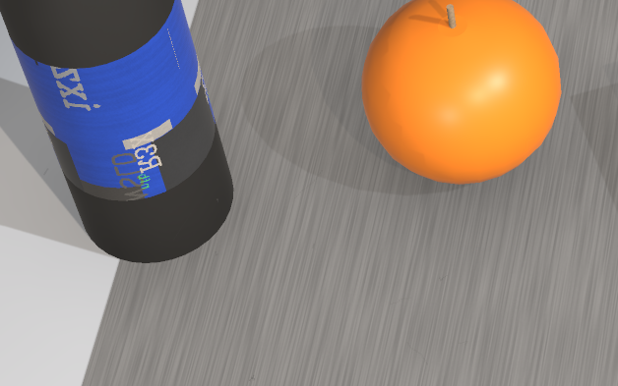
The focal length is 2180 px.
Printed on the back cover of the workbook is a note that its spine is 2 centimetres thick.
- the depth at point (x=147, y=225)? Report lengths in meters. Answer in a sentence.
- It's about 0.8 m away.
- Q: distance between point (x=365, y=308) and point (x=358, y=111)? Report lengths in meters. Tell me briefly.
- About 0.093 m apart.
